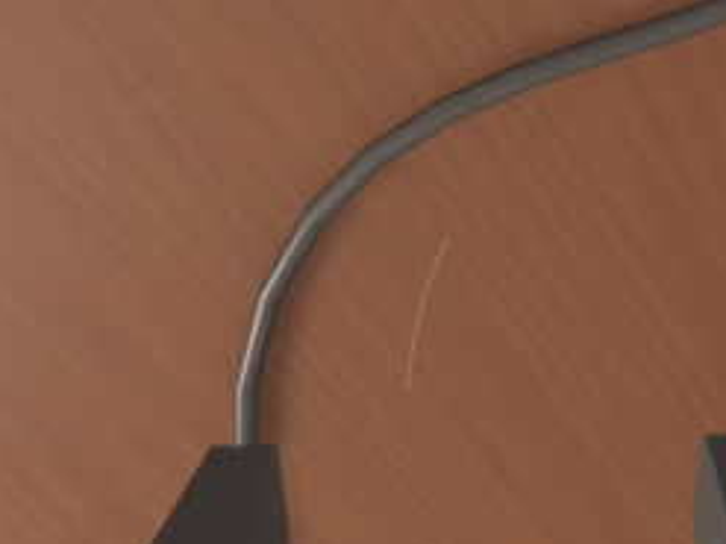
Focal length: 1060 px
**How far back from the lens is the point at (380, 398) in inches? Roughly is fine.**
9

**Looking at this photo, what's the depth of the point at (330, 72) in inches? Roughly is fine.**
7

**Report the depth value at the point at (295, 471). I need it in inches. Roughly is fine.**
9

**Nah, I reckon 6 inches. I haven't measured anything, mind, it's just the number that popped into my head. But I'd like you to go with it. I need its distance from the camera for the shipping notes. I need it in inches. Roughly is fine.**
9

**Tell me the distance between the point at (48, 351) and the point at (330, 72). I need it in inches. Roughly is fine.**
3

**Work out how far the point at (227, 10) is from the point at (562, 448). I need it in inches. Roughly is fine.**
5

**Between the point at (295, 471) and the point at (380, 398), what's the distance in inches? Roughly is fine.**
1

